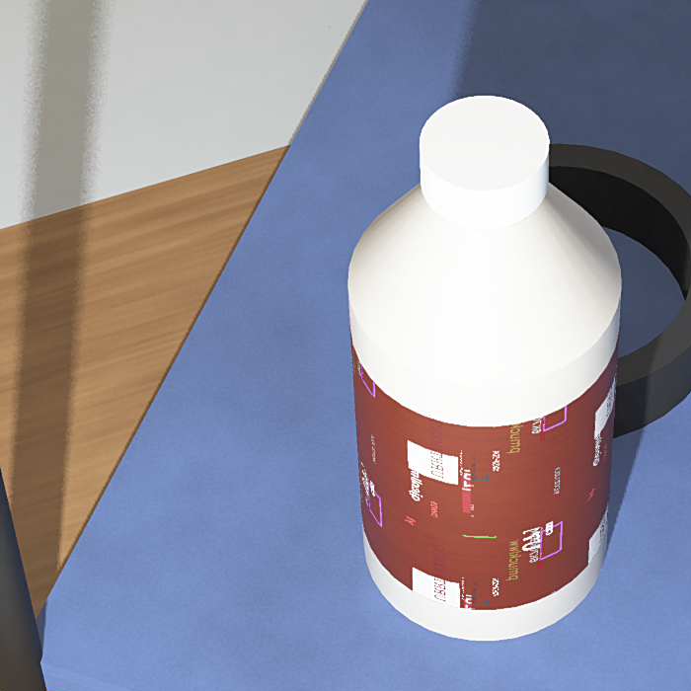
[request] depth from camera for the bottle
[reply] 26.1 in
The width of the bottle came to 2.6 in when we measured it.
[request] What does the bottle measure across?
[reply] 2.6 in
